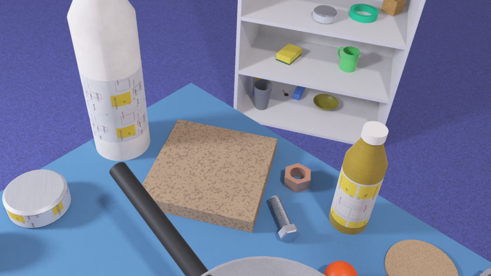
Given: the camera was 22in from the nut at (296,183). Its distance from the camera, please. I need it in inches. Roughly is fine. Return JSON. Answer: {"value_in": 22}
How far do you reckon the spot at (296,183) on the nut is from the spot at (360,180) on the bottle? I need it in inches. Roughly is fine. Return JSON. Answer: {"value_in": 4}
